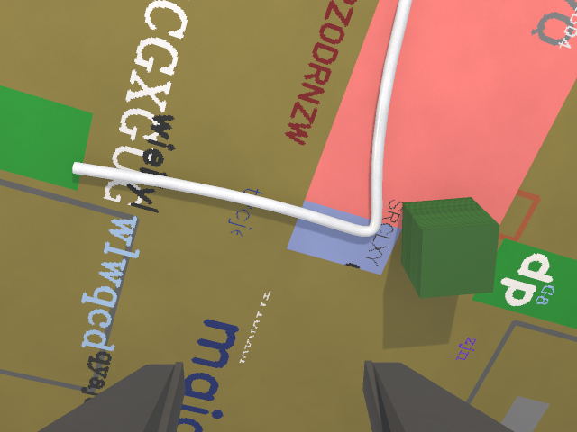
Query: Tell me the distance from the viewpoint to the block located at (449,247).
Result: about 27.6 cm
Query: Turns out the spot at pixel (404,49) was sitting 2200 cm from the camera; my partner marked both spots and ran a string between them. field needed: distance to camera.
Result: 2200 cm can't be right. It looks like about 27.5 cm.
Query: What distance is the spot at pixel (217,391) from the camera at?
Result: about 35.2 cm
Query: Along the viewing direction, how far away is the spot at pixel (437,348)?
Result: about 34.9 cm
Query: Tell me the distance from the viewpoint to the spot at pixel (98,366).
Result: about 33.9 cm
